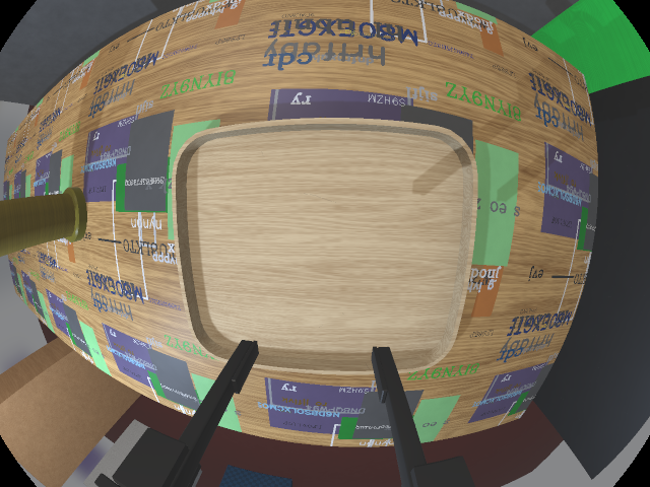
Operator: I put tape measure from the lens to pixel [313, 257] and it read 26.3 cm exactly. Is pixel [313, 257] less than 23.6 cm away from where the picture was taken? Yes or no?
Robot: No
